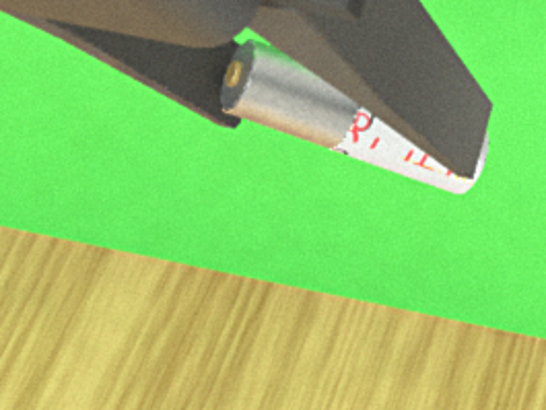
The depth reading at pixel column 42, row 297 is 715mm.
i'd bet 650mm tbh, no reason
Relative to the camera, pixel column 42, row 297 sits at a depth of 715mm.
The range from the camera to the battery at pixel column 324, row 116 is 388mm.
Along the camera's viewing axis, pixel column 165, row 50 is 372mm out.
